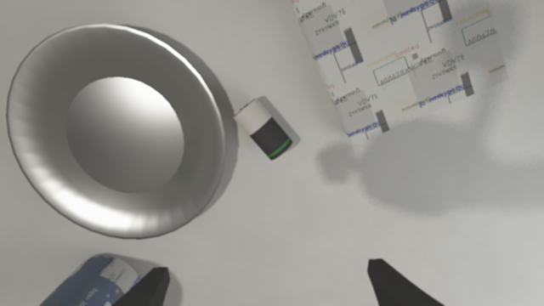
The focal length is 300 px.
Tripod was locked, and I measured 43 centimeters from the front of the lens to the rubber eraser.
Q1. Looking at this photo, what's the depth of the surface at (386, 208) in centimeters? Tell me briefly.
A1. The surface at (386, 208) sits about 29.2 centimeters away.

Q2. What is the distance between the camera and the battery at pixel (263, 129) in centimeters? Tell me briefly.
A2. Around 24.8 centimeters.

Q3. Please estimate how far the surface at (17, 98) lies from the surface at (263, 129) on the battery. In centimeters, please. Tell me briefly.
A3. They're about 21.4 centimeters apart.

